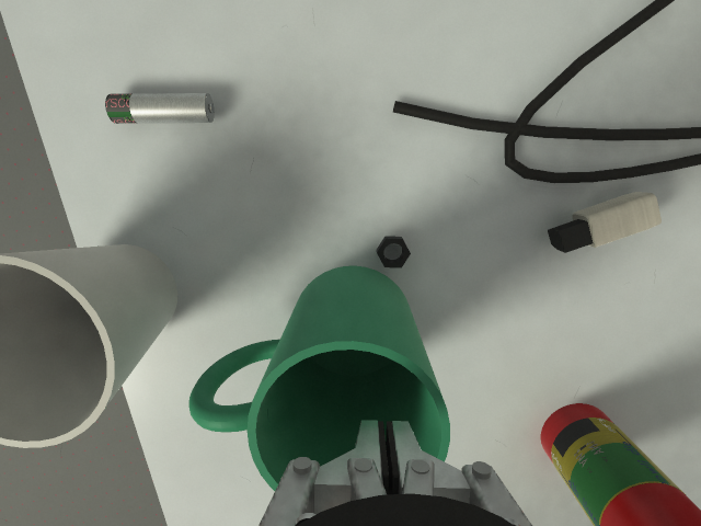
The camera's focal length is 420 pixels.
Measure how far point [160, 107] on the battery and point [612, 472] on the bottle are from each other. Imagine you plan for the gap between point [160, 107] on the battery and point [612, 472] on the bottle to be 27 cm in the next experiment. 28.3 cm.
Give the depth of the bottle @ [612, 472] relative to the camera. 20.2 cm.
